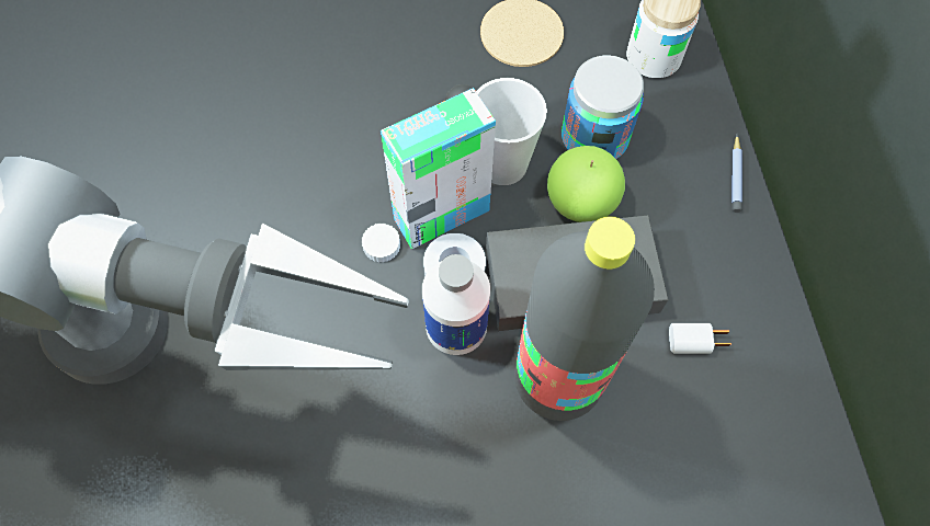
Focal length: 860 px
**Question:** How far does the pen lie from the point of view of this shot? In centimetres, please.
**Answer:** 91.7 centimeters from the camera.

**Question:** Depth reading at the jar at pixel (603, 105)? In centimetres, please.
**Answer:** Close to 84.4 centimeters.

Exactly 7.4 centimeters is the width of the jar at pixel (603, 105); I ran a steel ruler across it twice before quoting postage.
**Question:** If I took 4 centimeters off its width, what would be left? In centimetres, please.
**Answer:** That would be 3.4 centimeters.

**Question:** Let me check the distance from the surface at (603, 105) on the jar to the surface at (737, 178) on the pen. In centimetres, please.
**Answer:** I get 18.9 centimeters.

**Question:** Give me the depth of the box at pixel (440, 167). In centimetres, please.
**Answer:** It's 79.9 centimeters away.

